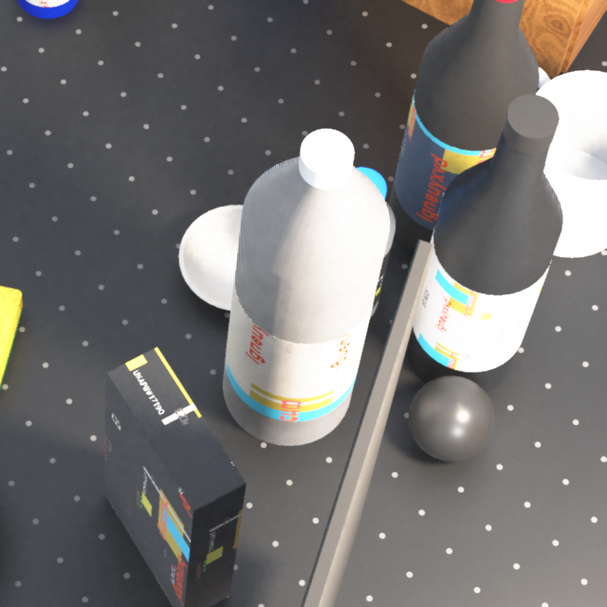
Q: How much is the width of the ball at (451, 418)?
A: 0.06 m
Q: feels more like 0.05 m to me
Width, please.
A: 0.06 m
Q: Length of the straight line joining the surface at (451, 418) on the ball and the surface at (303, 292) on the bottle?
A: 0.2 m
